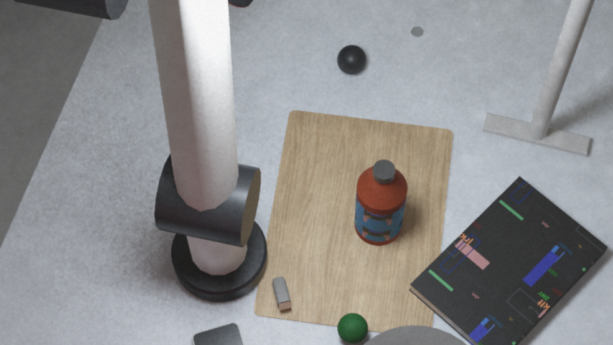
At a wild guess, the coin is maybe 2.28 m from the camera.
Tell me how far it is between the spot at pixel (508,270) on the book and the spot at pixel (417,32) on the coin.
0.44 m
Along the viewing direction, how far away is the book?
1.59 m
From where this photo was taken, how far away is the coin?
1.79 m
